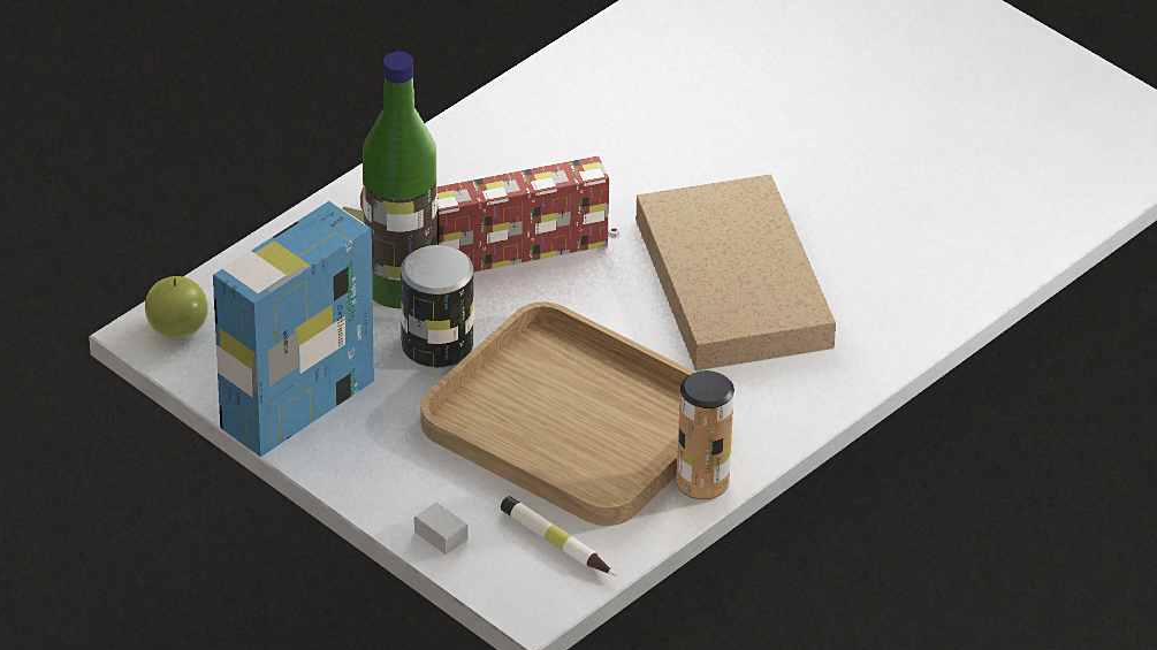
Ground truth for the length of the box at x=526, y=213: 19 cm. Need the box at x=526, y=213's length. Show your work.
True span = 19.0 cm (your figure)
Answer: 19.0 cm
